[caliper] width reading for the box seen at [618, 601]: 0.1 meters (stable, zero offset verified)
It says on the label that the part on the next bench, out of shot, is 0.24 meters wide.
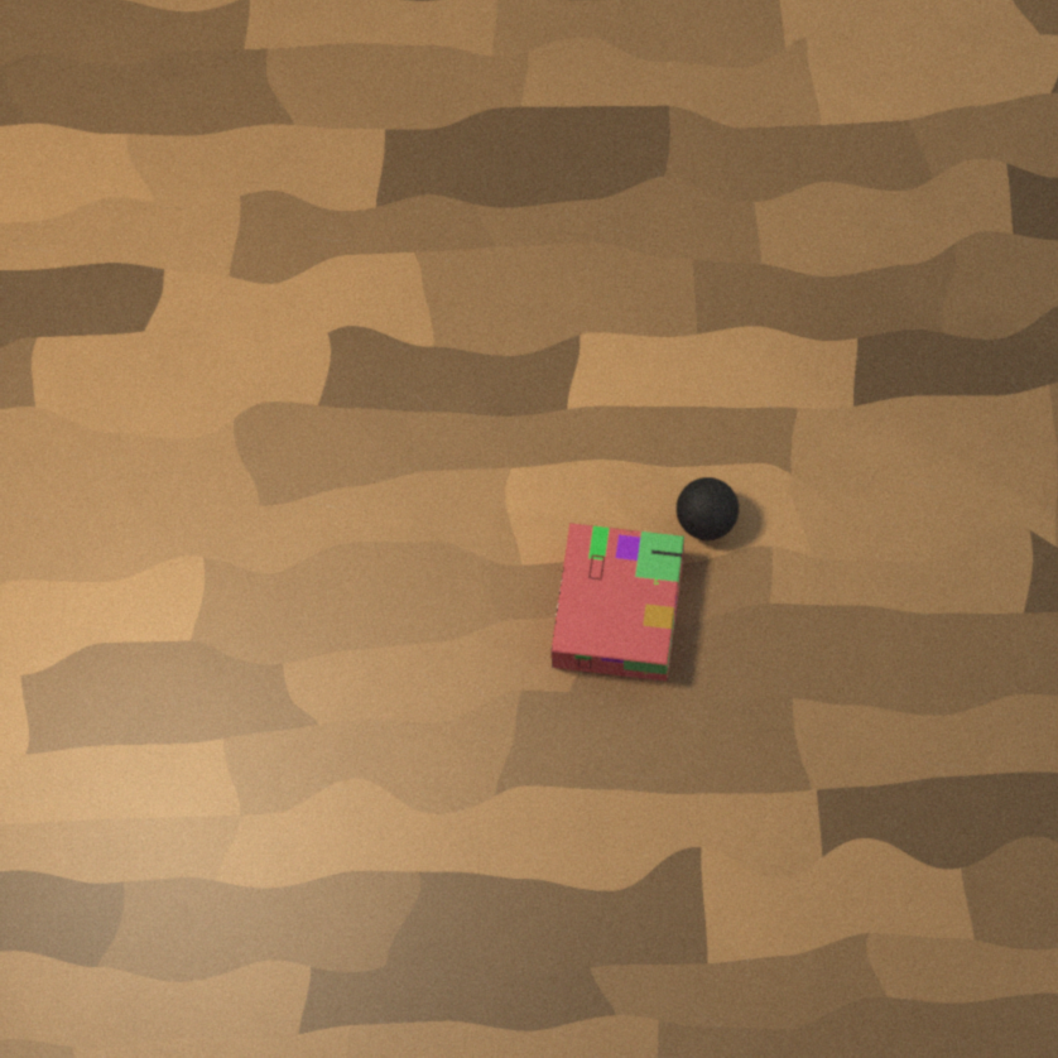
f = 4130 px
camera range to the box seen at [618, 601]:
3.52 meters.
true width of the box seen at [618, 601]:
0.1 meters.
